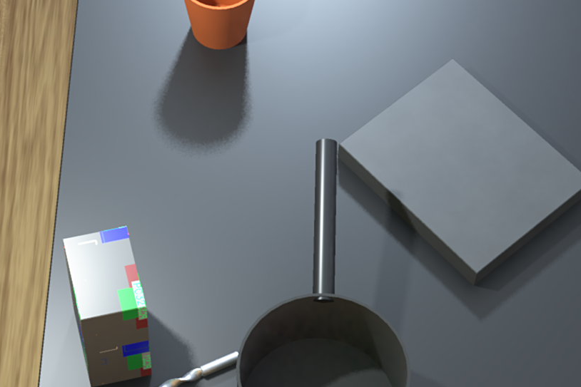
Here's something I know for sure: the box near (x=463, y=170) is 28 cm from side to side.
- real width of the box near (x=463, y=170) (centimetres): 28
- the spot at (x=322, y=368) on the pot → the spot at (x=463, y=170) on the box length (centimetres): 36
